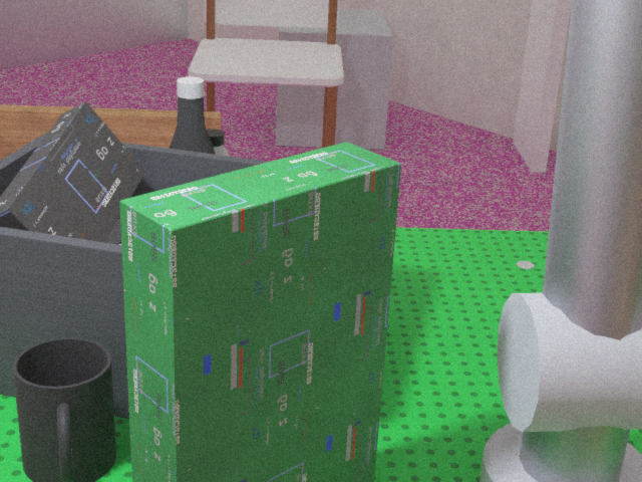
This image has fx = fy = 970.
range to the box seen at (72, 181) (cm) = 94
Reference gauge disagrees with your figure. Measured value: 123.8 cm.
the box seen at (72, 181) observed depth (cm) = 123.8
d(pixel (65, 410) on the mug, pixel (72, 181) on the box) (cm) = 35.3
